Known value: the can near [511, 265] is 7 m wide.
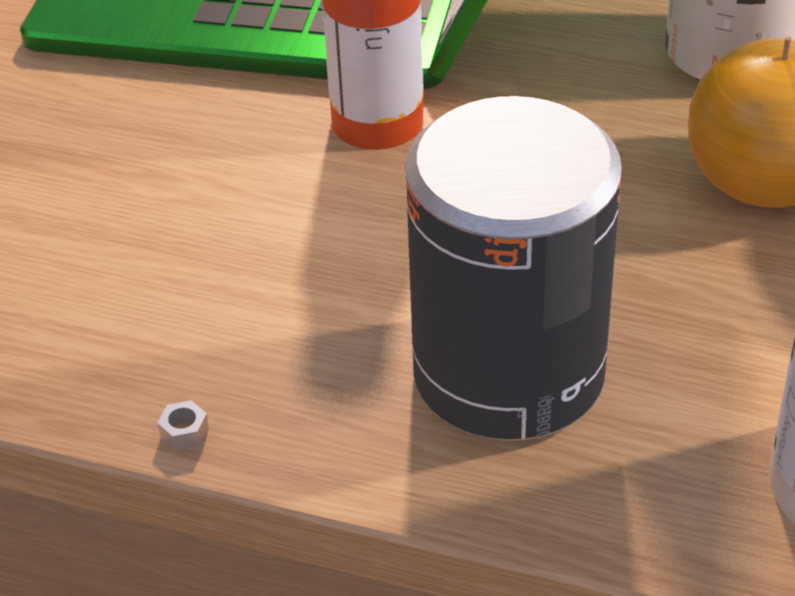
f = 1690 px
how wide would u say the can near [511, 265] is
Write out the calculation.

7 m can't be right, so I'll go by the picture.
Distance ≈ 59.6 cm
Edges: (409, 268), (613, 268)
Size in pixels = 613 - 409 = 204 px
Actual size = distance * size in pixels / focal length = 59.6 * 204 / 1690 = 7.2 cm
